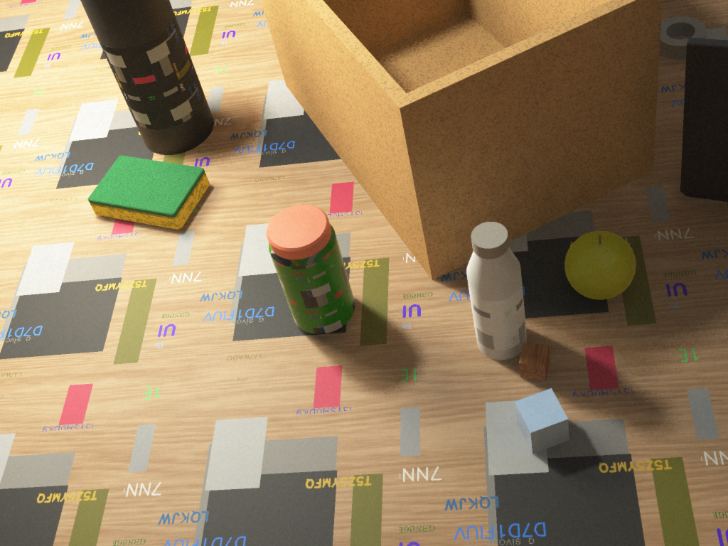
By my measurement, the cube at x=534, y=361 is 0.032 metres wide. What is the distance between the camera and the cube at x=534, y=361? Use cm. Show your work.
Actual size ≈ 3.2 cm (your figure)
Edges: (520, 359), (549, 363)
Size in pixels = sqrt((549 - 520)^2 + (363 - 359)^2) = 29 px
Focal length ≈ 1010 px
Distance from the camera = focal length * actual size / size in pixels = 1010 * 3.2 / 29 = 111.4 cm
